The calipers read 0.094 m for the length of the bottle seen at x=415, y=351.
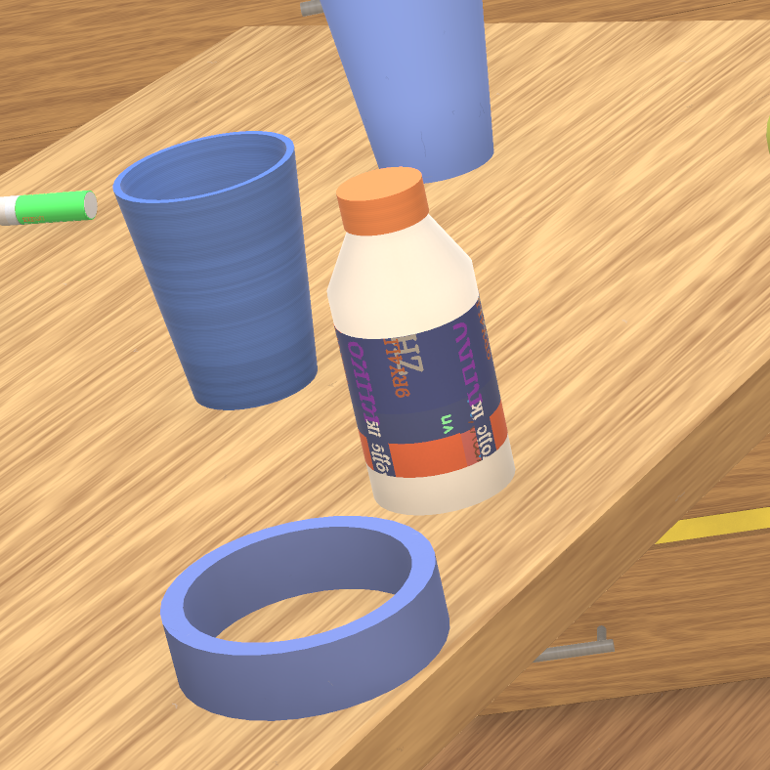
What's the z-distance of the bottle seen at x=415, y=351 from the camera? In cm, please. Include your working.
Physical span ≈ 9.4 cm (from the question)
Edges: (375, 170), (451, 511)
Span in the image = sqrt((451 - 375)^2 + (511 - 170)^2) = 349 px
Focal length ≈ 2870 px
Distance from the camera = focal length * physical span / span in the image = 2870 * 9.4 / 349 = 77.3 cm
